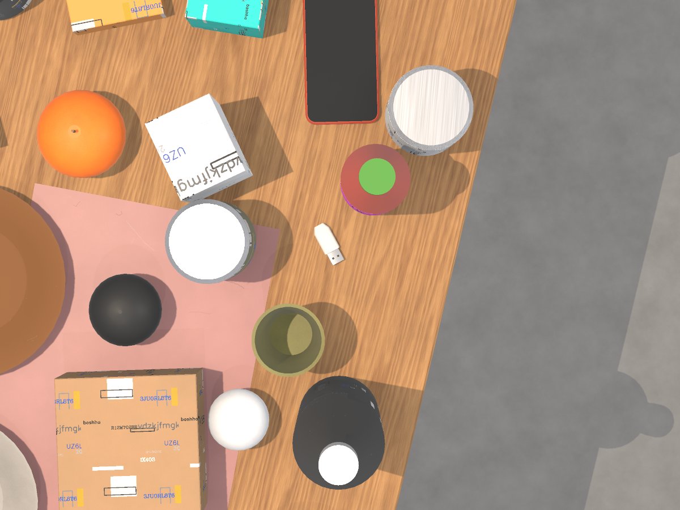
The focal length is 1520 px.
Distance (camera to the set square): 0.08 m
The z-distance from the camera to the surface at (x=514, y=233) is 2.33 m.
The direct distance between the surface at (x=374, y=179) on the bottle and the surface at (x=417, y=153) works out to 0.16 m.
